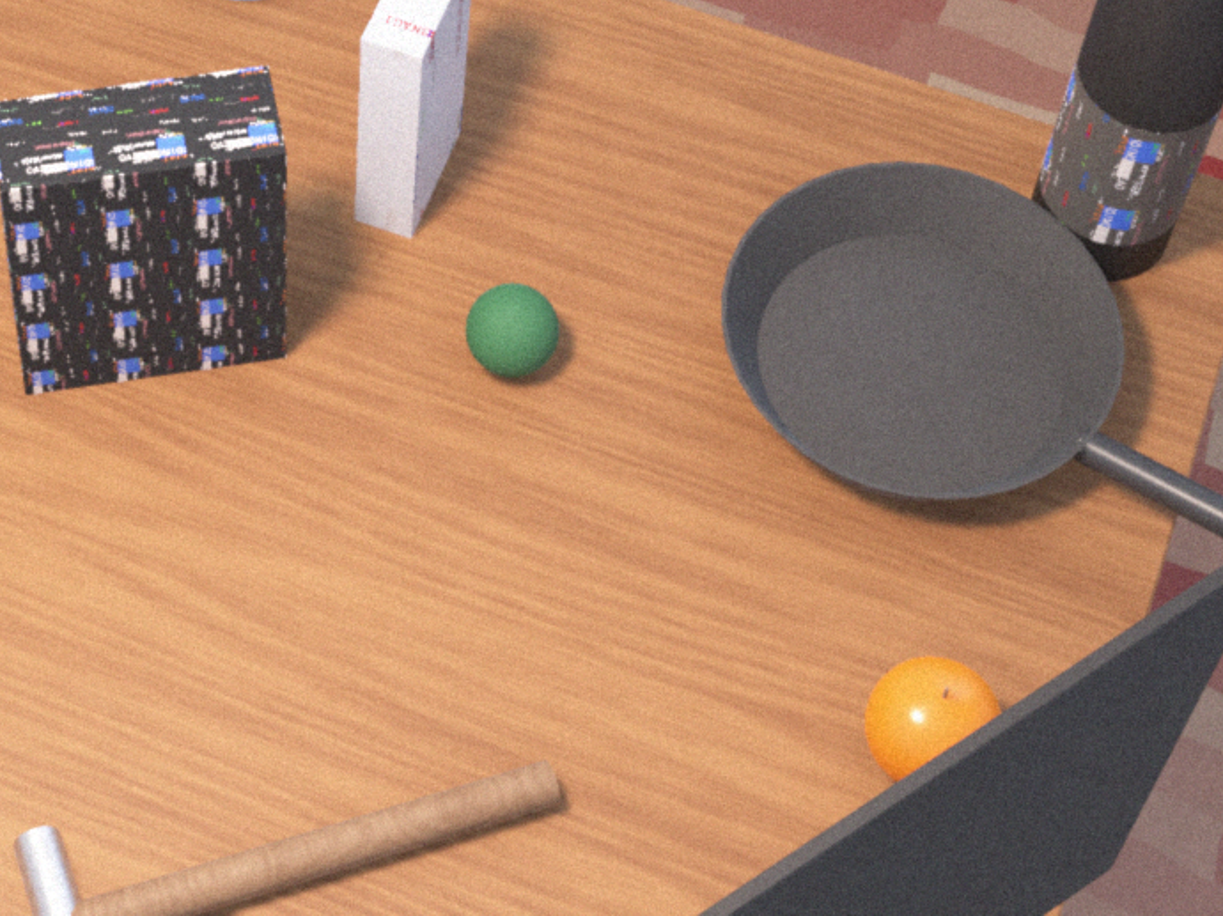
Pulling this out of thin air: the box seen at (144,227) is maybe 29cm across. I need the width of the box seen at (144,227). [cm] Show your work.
Distance ~ 179.0 cm
Edge pixels: (7, 248), (286, 211)
Size in the image = sqrt((286 - 7)**2 + (248 - 211)**2) = 281 px
Focal length ~ 3160 px
True size = distance * size in the image / focal length = 179.0 * 281 / 3160 = 15.9 cm
